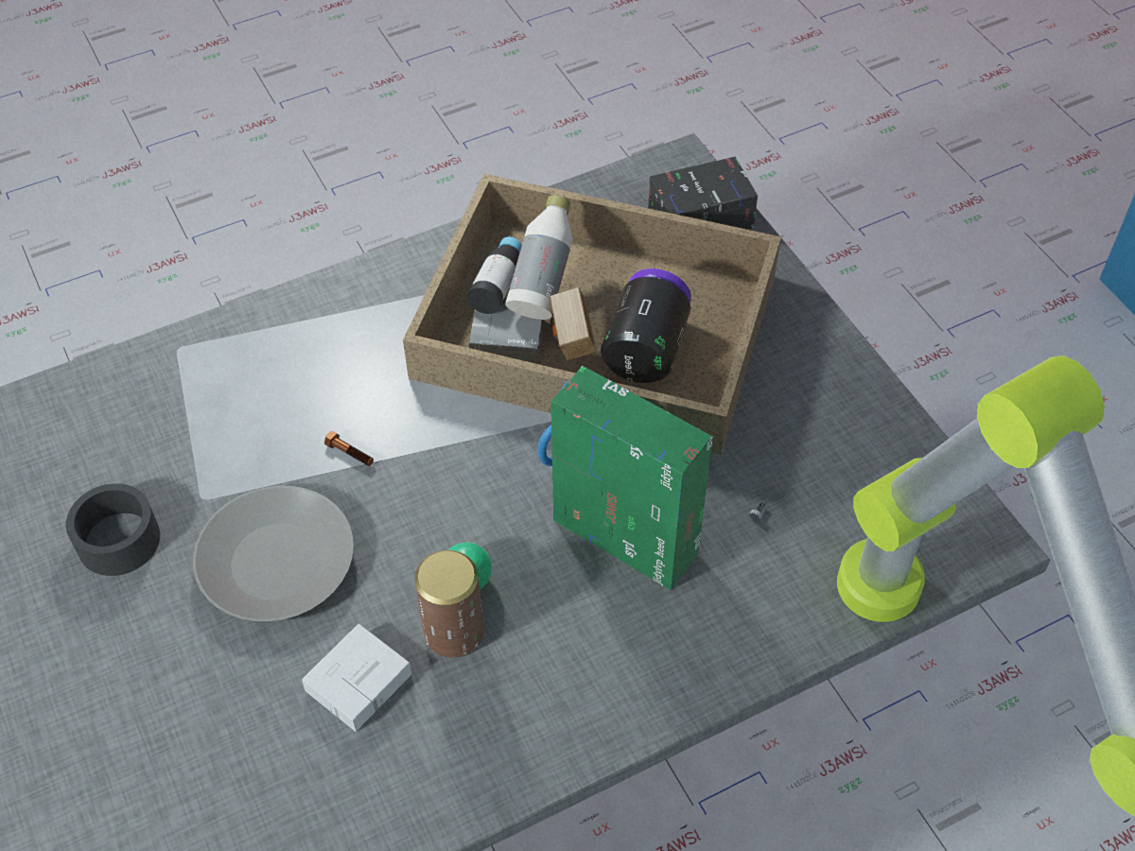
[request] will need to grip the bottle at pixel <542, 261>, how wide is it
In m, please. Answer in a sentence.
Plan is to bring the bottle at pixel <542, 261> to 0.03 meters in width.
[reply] The span of the bottle at pixel <542, 261> from edge to edge is 0.06 meters.
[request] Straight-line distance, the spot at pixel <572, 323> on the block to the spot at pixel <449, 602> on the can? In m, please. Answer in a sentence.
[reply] The 3D distance between the spot at pixel <572, 323> on the block and the spot at pixel <449, 602> on the can comes to 0.42 meters.
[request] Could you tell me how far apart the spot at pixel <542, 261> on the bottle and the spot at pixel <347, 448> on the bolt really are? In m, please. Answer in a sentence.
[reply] As the crow flies, the spot at pixel <542, 261> on the bottle to the spot at pixel <347, 448> on the bolt is 0.33 meters.
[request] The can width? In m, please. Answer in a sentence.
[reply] The true width of the can is 0.06 meters.
